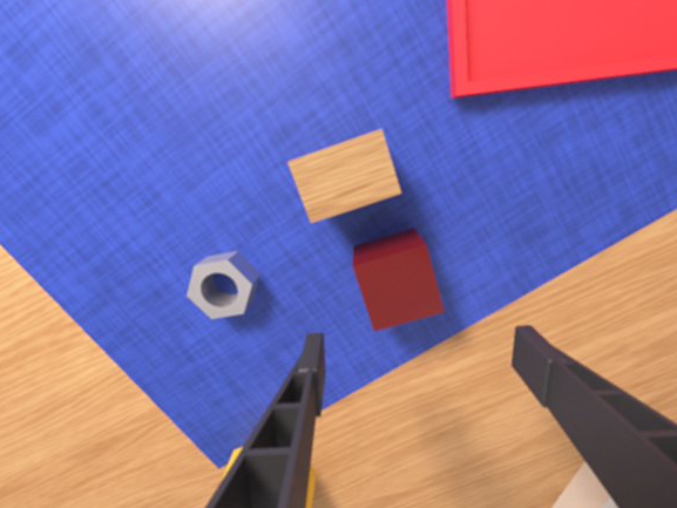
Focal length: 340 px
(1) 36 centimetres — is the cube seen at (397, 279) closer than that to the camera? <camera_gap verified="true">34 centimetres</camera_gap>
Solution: Yes.
